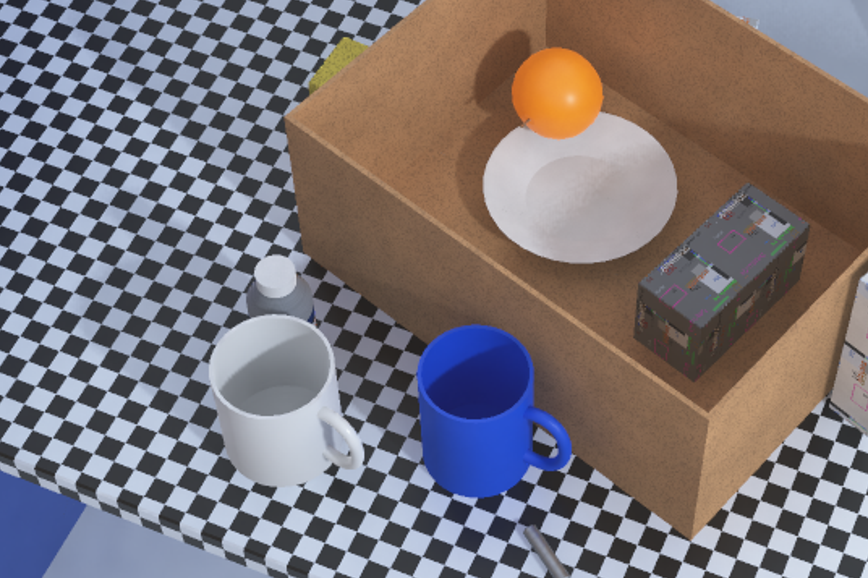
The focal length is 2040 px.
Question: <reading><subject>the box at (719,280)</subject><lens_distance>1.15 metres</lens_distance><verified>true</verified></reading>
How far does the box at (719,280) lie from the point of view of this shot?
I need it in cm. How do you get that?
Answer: Distance = 115.0 cm (your figure)
There's nothing to calculate: the depth is 115.0 cm.
